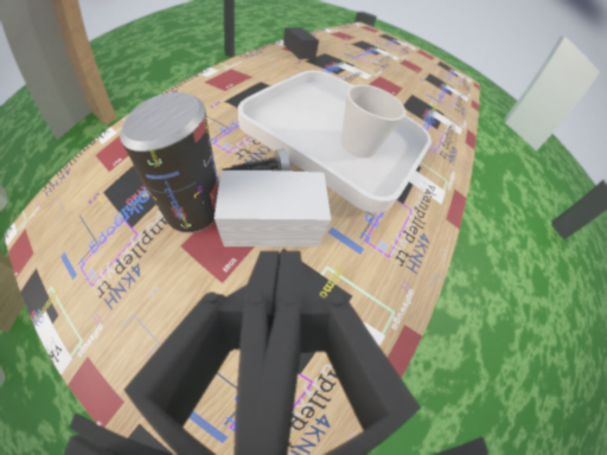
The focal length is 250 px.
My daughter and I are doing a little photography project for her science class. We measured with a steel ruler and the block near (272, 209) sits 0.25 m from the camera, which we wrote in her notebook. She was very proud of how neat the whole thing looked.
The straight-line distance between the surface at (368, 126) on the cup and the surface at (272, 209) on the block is 0.191 m.
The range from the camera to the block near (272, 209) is 0.25 m.
